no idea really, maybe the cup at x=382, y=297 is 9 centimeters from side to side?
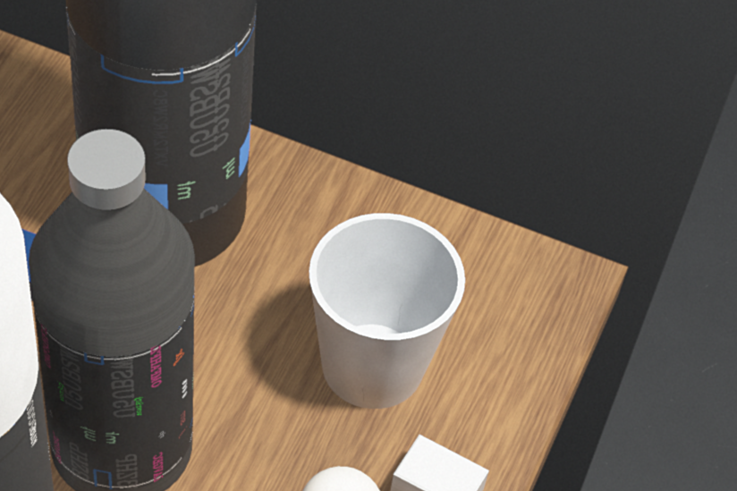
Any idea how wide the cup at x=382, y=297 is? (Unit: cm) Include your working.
Distance ≈ 86.0 cm
Opposite edges: (309, 275), (440, 339)
Span in pixels = √((440 - 309)² + (339 - 275)²) = 146 px
Focal length ≈ 1840 px
Real span = distance × span in pixels / focal length = 86.0 × 146 / 1840 = 6.8 cm
